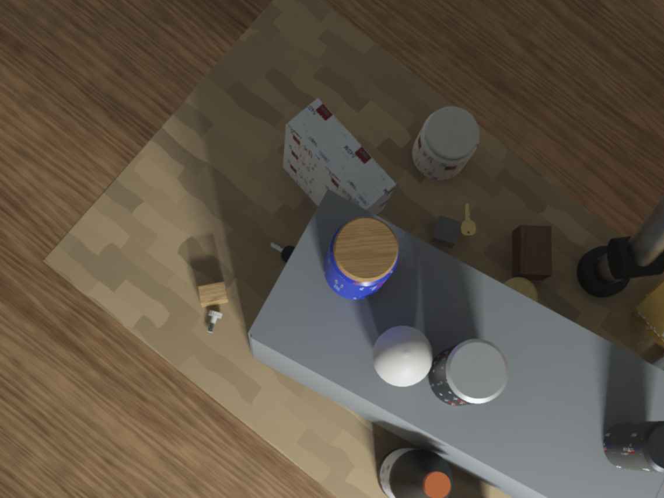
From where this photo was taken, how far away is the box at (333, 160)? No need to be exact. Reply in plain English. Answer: It's roughly 132 cm from the lens.
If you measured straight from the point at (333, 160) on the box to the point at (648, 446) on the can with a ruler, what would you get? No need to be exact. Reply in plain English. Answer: They're about 53 cm apart.
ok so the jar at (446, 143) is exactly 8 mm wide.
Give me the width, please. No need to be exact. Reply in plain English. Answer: It looks closer to 8 cm, so I'd double-check that 8 mm.
